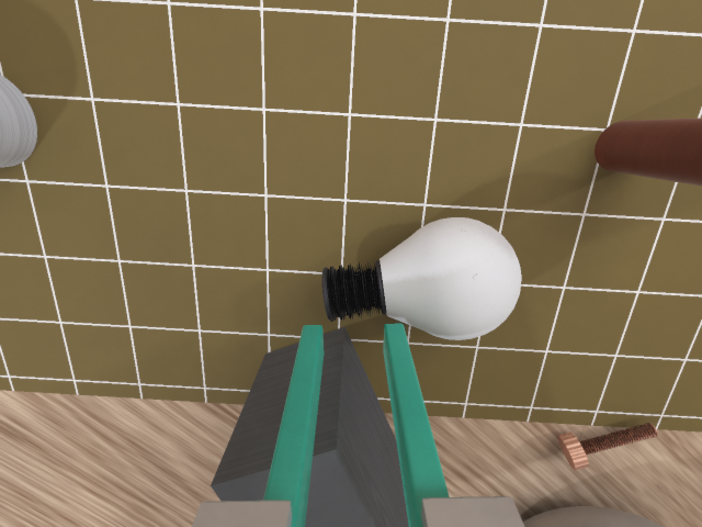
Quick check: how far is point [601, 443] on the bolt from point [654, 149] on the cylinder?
In the real scene, point [601, 443] on the bolt and point [654, 149] on the cylinder are separated by 16.9 cm, point to point.
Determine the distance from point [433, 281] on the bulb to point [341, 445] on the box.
The vector from point [433, 281] on the bulb to point [341, 445] on the box has a length of 6.9 cm.
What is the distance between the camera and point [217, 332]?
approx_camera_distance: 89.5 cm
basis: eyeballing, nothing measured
Along the camera's viewing axis, point [217, 332] is 21 cm out.
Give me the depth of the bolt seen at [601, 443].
Seen from the camera, the bolt seen at [601, 443] lies at a depth of 21.6 cm.
